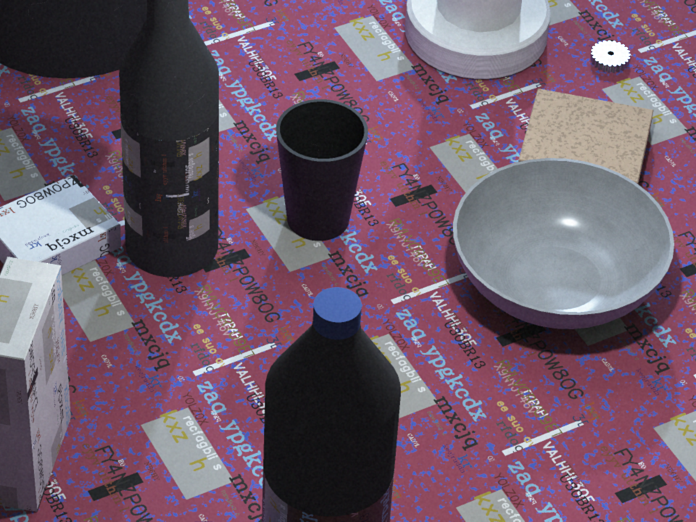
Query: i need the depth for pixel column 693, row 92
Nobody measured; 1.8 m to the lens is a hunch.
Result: 2.1 m
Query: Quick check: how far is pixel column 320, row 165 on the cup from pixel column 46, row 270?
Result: 0.29 m
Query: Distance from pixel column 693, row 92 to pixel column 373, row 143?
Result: 0.3 m
